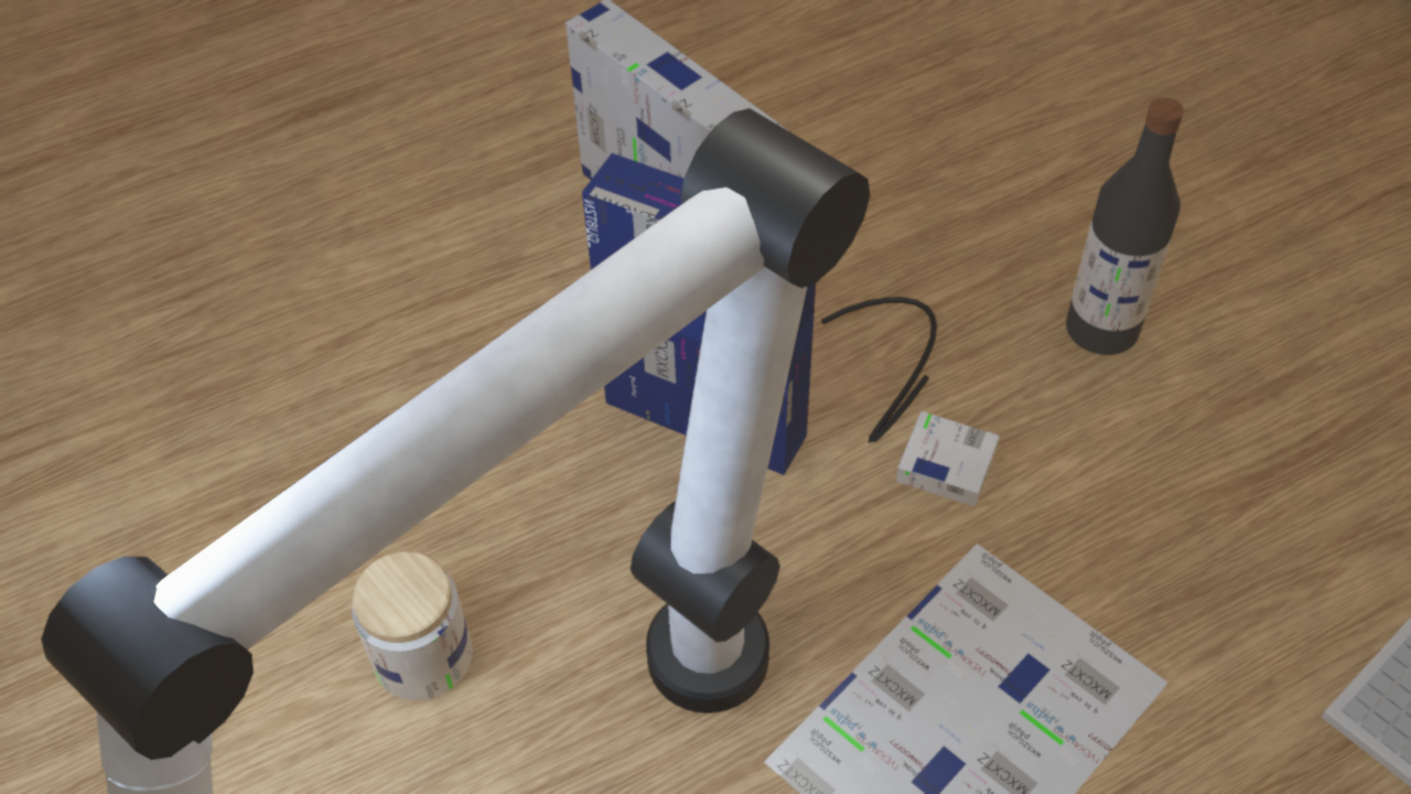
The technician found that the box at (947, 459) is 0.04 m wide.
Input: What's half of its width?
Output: 0.02 m
